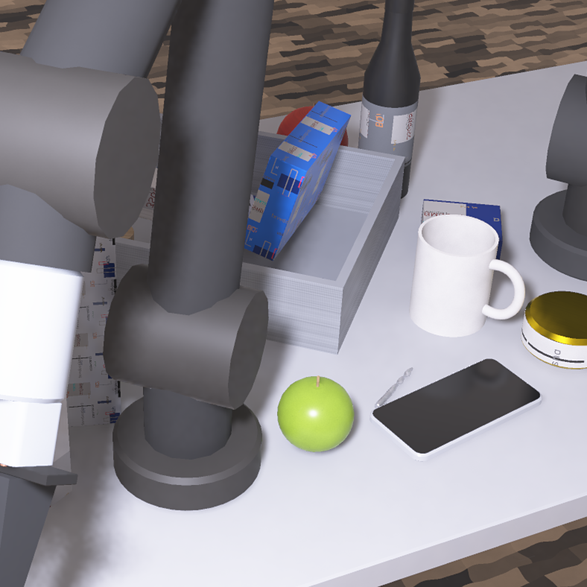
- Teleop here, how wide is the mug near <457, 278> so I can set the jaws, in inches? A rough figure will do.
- roughly 4 inches
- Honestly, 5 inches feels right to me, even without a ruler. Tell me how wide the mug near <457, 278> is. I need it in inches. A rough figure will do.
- Maybe 4 inches.
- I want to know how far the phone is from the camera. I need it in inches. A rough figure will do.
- Approximately 45 inches.
